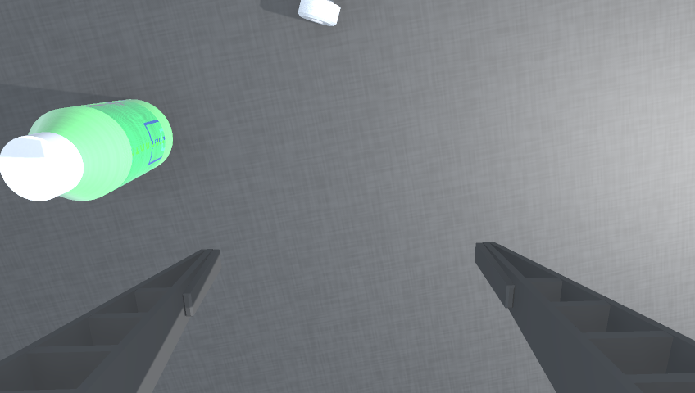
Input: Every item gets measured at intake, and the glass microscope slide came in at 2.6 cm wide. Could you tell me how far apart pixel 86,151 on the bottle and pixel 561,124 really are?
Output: around 29.6 cm
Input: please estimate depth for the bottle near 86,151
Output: around 21.9 cm
